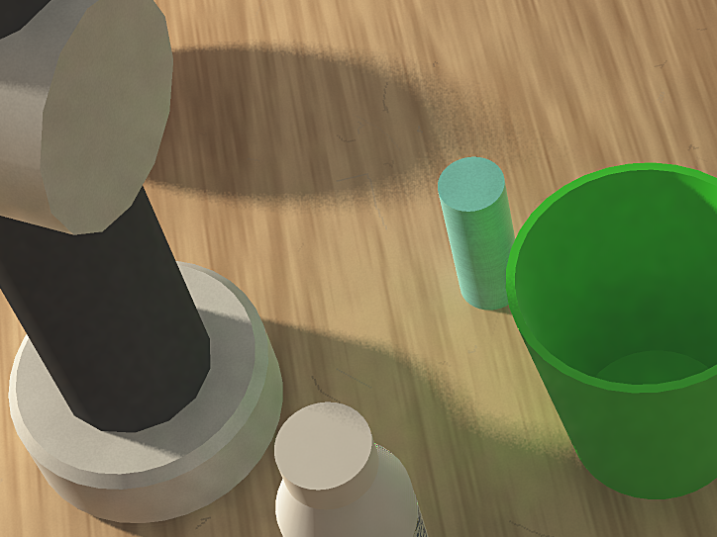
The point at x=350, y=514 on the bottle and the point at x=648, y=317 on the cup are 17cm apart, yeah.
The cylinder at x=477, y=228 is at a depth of 72cm.
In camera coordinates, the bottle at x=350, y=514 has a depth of 61cm.
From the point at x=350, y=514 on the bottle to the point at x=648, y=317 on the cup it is 17cm.
